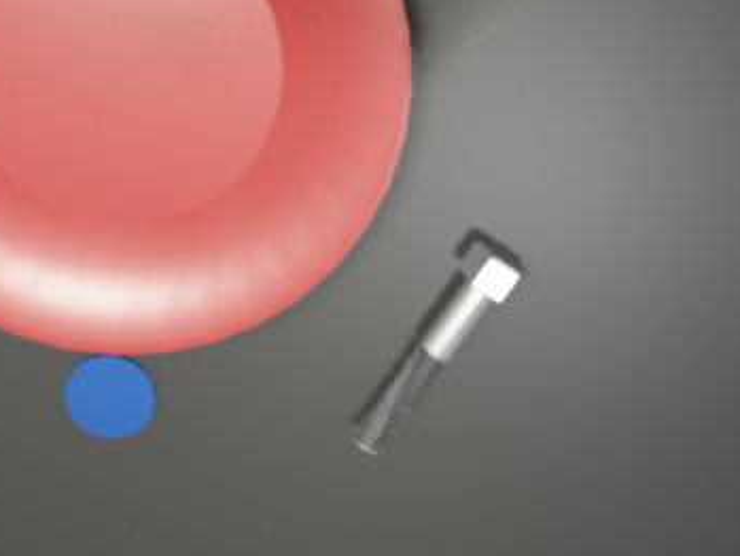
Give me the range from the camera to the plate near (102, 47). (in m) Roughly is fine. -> ~0.3 m.
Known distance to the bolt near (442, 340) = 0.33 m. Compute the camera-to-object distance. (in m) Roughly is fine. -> 0.33 m.
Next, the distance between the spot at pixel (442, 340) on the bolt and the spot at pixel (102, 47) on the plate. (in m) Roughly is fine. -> ~0.12 m.
